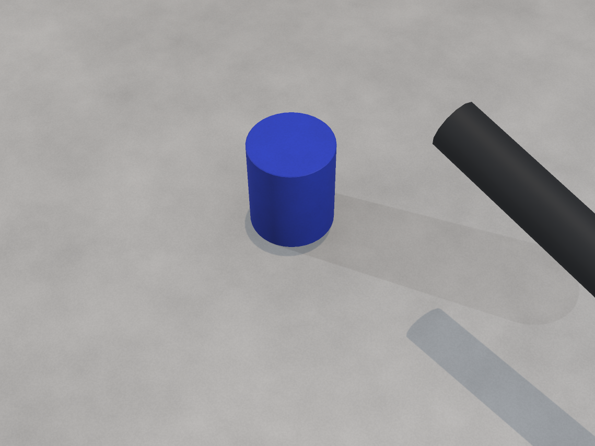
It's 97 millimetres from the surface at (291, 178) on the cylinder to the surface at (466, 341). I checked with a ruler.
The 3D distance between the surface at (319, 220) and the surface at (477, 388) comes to 97 millimetres.
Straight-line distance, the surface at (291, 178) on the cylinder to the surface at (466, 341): 97 millimetres.
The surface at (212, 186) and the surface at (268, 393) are 112 millimetres apart.
